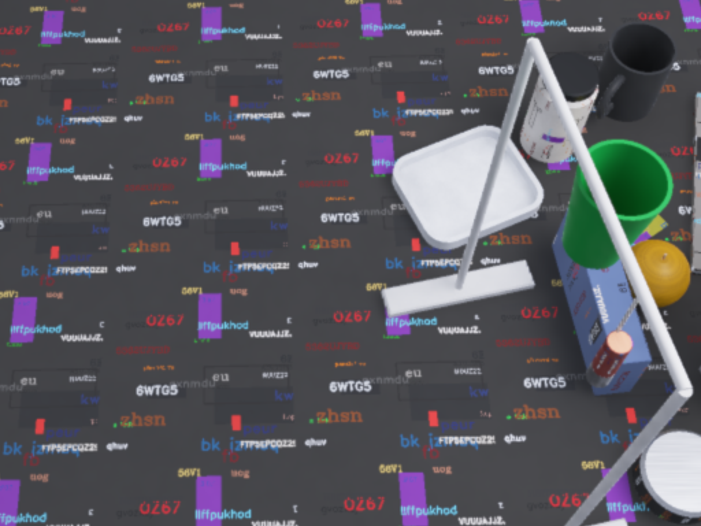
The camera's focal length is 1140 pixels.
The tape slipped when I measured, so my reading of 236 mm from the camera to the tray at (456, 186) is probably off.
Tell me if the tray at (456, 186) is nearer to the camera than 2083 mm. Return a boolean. true
